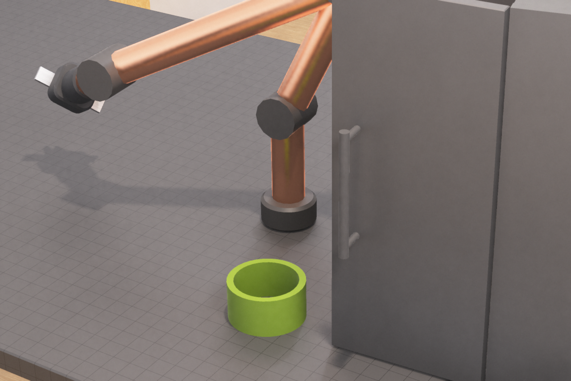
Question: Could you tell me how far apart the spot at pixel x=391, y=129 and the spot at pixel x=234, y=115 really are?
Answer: 0.72m.

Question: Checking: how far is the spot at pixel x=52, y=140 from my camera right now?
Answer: 2.01m.

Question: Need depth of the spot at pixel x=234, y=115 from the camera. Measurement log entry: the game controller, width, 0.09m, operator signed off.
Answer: 2.08m.

